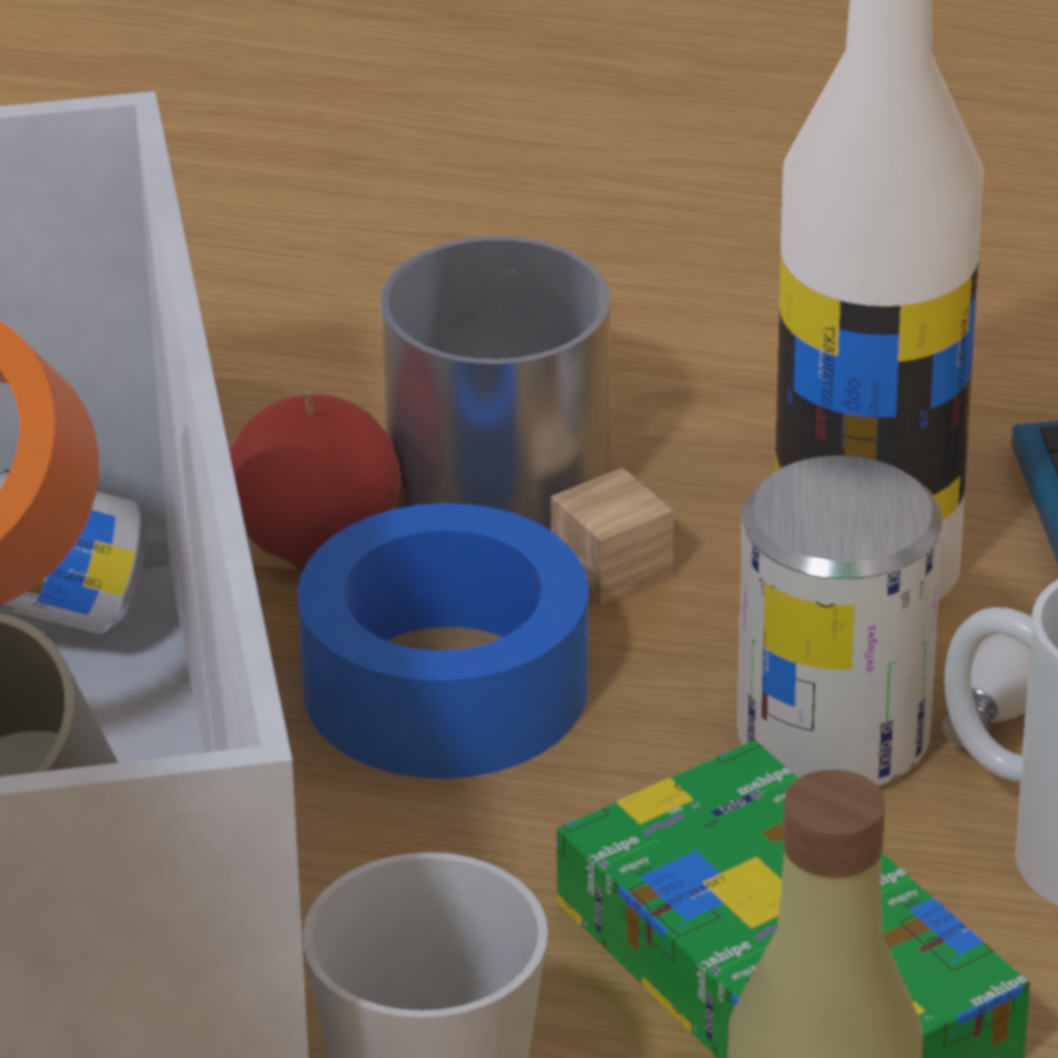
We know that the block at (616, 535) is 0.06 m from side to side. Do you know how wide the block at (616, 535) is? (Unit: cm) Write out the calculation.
Actual size ≈ 6.0 cm (your figure)
No estimate is needed, so the answer is 6.0 cm.
